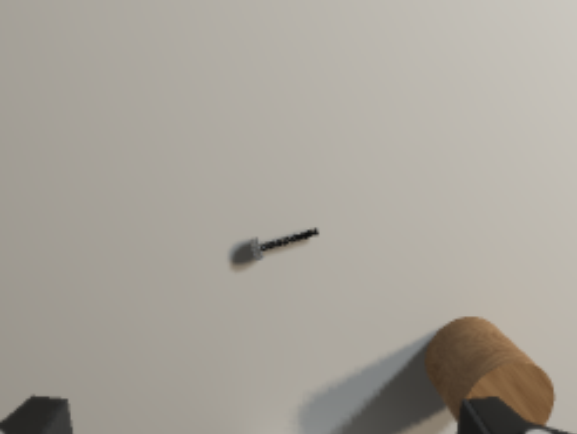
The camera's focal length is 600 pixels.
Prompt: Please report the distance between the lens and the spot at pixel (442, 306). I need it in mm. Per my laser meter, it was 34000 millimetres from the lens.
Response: It looks closer to 263 millimetres, so I'd double-check that 34000 millimetres.

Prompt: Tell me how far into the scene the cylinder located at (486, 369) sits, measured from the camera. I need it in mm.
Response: Roughly 213 millimetres

